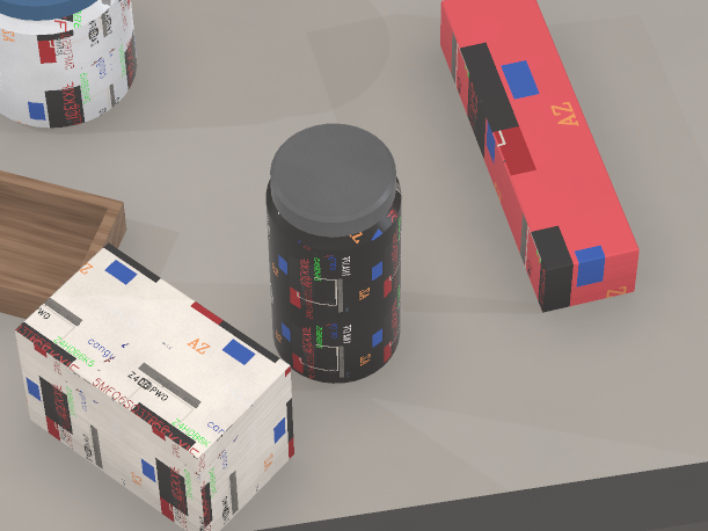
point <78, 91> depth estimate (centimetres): 152
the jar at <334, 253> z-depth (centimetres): 136
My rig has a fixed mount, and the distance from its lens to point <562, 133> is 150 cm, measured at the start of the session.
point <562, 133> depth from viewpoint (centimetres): 150
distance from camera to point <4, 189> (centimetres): 151
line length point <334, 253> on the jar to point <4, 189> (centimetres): 23
